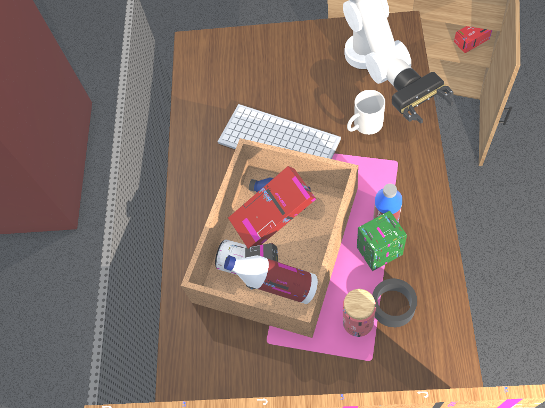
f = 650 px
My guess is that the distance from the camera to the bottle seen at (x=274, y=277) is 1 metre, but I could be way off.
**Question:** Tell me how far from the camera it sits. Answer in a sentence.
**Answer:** The bottle seen at (x=274, y=277) sits 1.37 metres from the camera.

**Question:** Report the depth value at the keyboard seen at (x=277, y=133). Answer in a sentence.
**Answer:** Relative to the camera, the keyboard seen at (x=277, y=133) sits at a depth of 1.74 metres.

